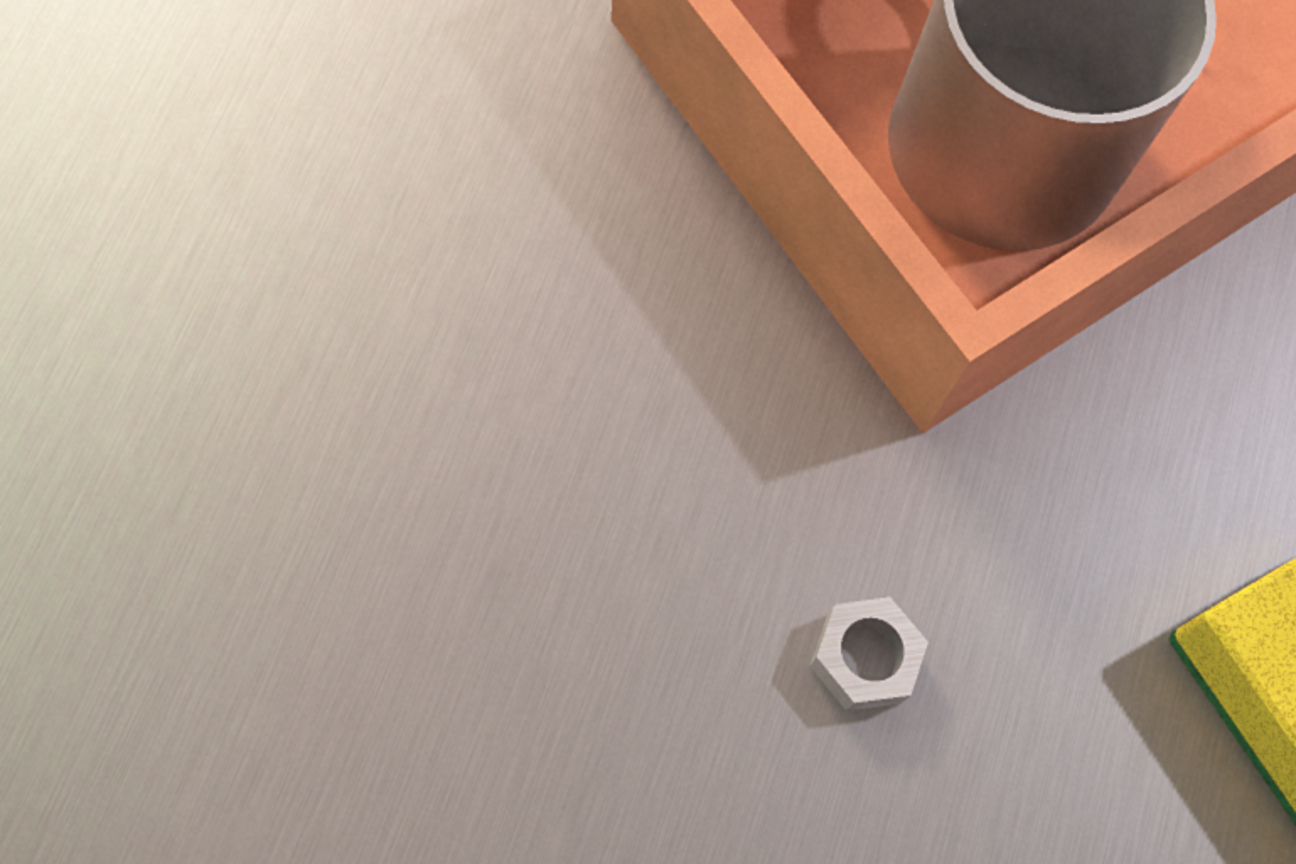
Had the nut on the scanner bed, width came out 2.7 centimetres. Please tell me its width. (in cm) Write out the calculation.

Actual span ~ 2.7 cm, as given
So the width is 2.7 cm.
